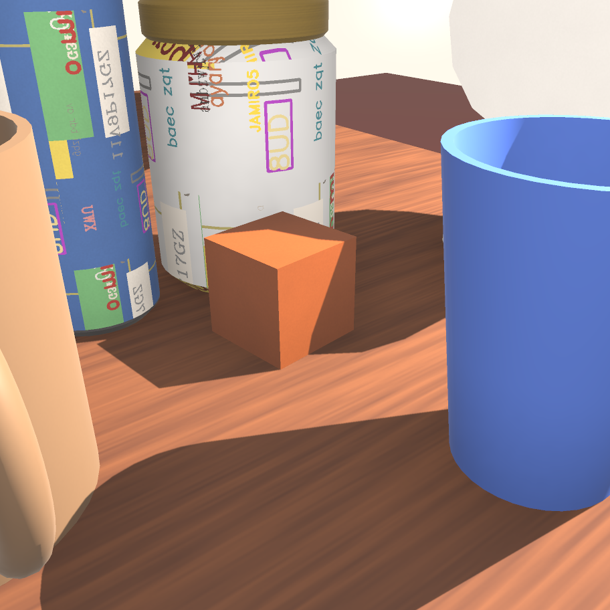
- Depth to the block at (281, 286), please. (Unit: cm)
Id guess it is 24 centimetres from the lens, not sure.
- 21.9cm
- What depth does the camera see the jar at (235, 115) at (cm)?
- 24.3cm
